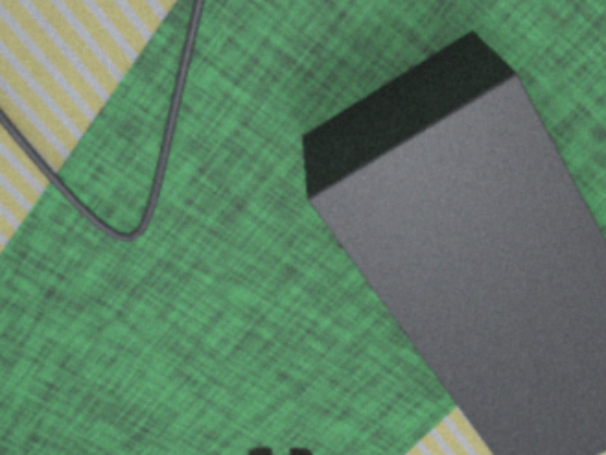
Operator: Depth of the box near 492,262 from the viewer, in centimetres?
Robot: 30.4 cm
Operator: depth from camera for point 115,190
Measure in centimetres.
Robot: 36.2 cm
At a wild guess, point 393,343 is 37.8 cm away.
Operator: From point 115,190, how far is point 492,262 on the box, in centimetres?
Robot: 18 cm
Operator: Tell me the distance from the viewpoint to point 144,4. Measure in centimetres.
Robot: 32.3 cm
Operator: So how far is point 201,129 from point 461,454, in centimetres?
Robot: 25.1 cm
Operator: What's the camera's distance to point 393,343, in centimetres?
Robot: 40.9 cm
